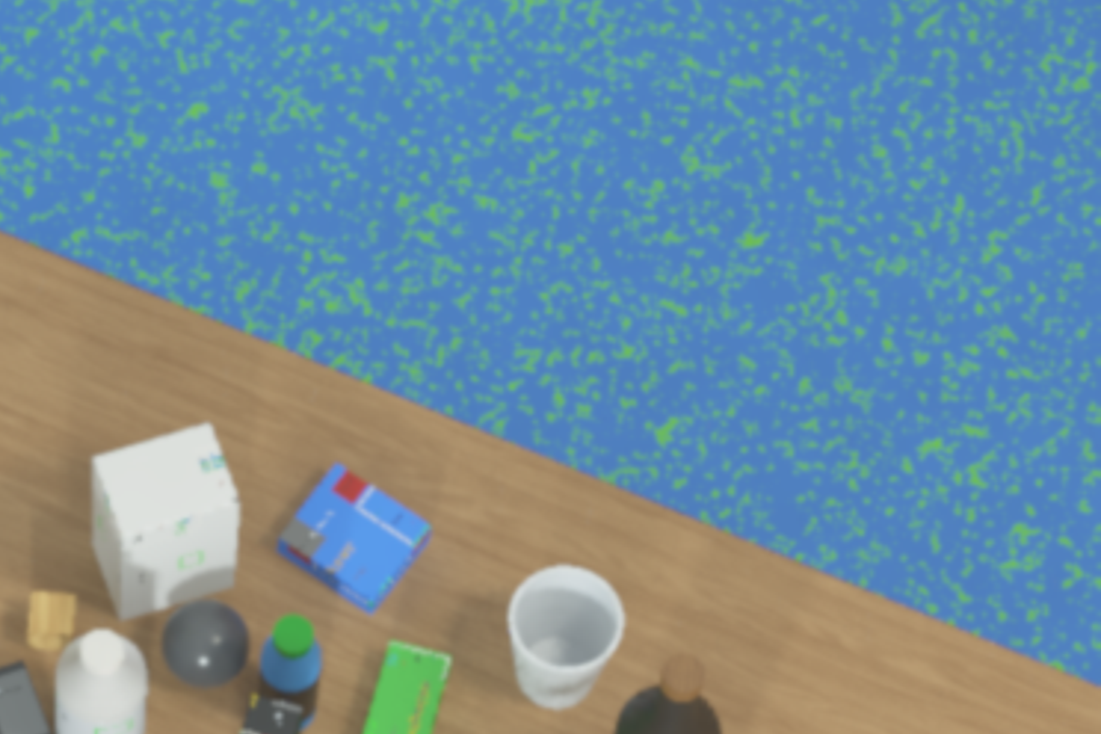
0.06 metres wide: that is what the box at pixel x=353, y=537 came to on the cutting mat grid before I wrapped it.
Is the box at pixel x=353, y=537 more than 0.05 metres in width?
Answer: yes
